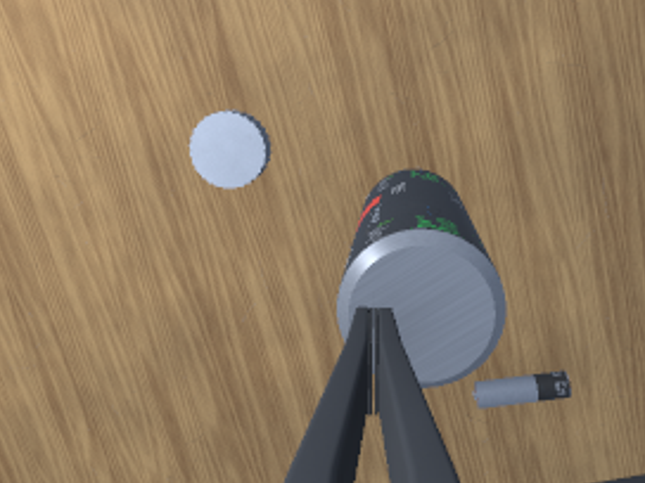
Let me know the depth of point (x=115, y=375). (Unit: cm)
35.8 cm
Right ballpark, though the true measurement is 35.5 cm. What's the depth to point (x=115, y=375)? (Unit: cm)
35.5 cm
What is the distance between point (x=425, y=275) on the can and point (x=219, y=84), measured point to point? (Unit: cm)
17.5 cm
